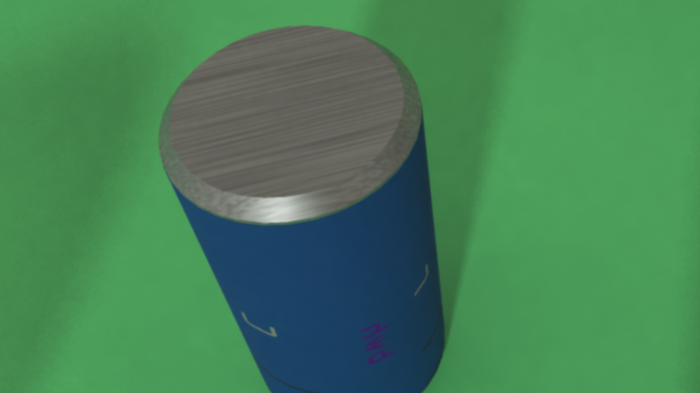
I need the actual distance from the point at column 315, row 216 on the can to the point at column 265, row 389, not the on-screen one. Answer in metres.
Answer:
approximately 0.125m
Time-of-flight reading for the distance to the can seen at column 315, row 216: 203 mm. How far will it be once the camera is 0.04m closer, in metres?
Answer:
0.163m
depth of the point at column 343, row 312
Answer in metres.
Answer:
approximately 0.236m
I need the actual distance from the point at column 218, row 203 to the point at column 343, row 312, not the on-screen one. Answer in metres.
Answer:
approximately 0.05m
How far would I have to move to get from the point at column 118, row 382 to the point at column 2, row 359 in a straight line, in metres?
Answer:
approximately 0.047m
